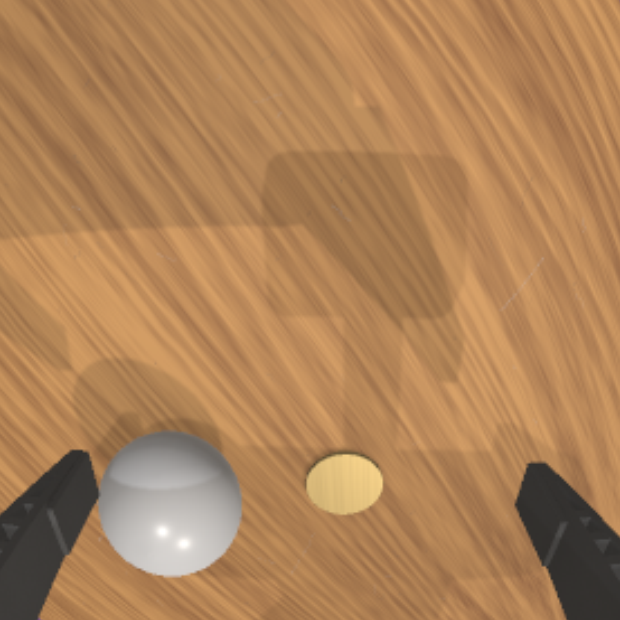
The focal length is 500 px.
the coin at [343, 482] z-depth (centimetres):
15.1
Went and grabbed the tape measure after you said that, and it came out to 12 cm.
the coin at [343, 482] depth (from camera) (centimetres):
12
